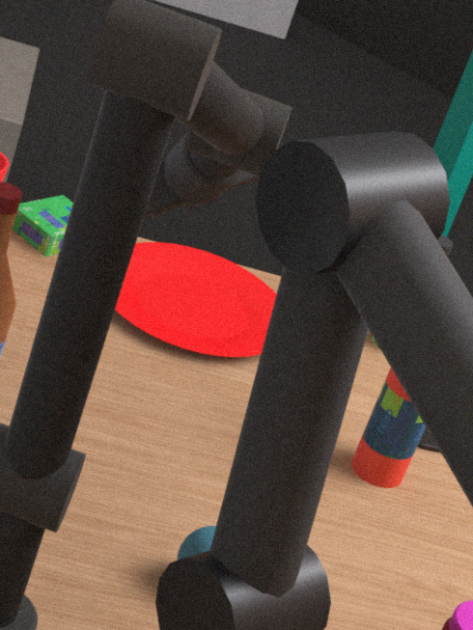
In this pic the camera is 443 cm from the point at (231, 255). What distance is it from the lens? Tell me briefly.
The point at (231, 255) is at a depth of 443 cm.
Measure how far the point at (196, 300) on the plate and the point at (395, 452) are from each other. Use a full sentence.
As the crow flies, the point at (196, 300) on the plate to the point at (395, 452) is 36 cm.
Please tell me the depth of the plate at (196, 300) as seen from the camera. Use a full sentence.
Relative to the camera, the plate at (196, 300) sits at a depth of 235 cm.
